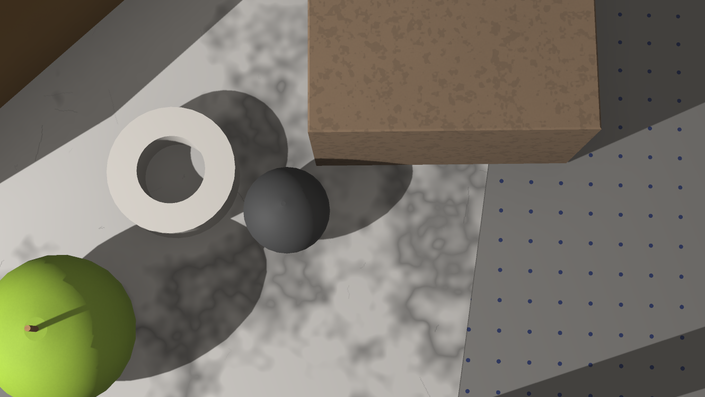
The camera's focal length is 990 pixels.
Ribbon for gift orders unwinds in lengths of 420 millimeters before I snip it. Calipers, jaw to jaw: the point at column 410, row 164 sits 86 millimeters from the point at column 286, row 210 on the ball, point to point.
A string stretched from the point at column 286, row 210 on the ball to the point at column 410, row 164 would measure 86 millimeters.
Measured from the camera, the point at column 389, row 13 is 485 millimeters away.
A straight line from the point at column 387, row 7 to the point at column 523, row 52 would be 70 millimeters long.
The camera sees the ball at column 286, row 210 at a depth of 511 millimeters.
